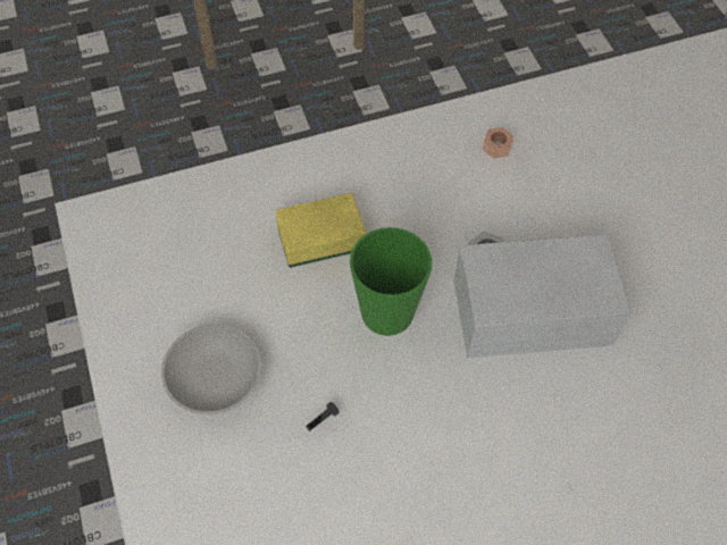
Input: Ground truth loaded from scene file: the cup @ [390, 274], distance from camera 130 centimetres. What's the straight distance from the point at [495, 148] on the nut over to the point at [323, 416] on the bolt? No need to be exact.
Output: 54 centimetres
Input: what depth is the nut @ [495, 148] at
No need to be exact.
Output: 145 centimetres
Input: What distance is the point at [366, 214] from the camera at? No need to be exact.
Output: 141 centimetres
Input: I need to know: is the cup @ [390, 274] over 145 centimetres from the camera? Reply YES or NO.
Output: NO
